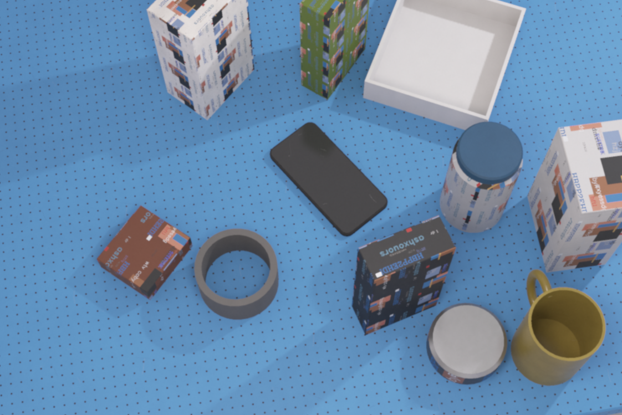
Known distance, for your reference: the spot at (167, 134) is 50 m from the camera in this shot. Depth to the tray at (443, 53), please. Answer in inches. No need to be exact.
about 51 in

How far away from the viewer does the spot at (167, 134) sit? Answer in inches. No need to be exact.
It looks closer to 50 in, so I'd double-check that 50 m.

